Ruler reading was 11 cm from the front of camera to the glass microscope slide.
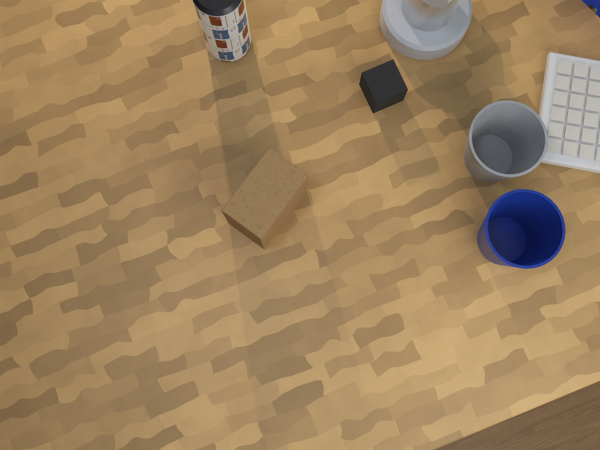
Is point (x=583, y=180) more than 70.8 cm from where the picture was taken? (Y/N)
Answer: Y
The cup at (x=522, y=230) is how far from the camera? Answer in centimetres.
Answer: 85.3 cm
